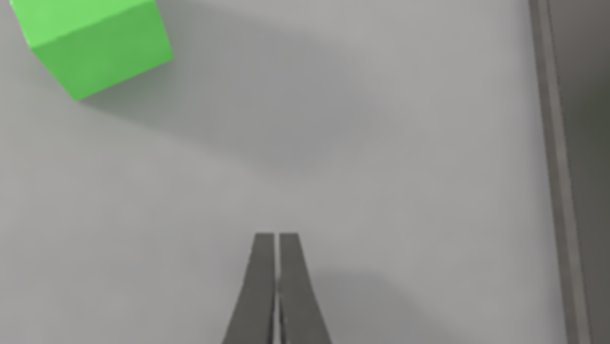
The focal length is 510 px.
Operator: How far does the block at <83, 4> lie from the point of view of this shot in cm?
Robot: Approximately 11 centimeters
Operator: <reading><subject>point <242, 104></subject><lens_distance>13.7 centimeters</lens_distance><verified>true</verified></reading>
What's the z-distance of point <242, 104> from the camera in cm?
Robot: 13.7 centimeters
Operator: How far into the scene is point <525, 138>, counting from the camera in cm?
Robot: Approximately 14.1 centimeters
